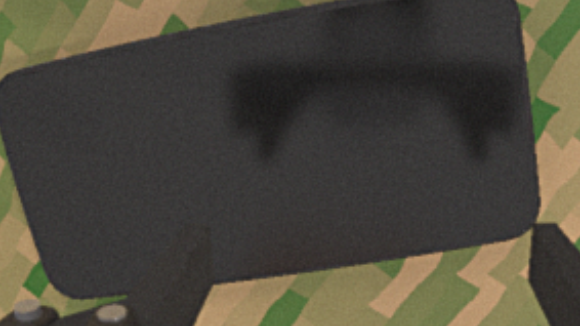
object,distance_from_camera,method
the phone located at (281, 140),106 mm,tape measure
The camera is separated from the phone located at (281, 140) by 106 mm.
